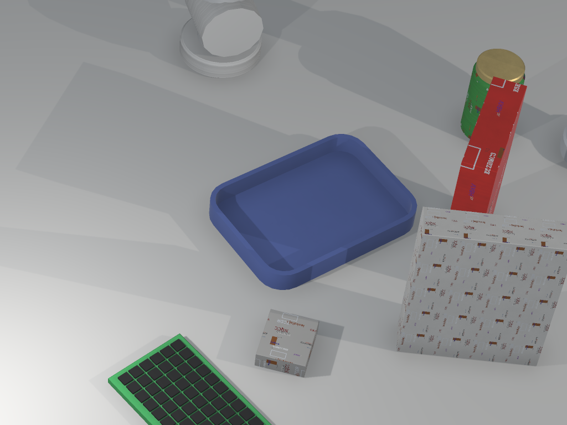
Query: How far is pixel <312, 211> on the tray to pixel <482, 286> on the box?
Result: About 39 cm
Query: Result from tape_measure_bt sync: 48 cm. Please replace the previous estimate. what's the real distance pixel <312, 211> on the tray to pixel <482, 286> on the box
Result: 48 cm
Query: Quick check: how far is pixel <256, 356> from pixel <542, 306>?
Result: About 51 cm
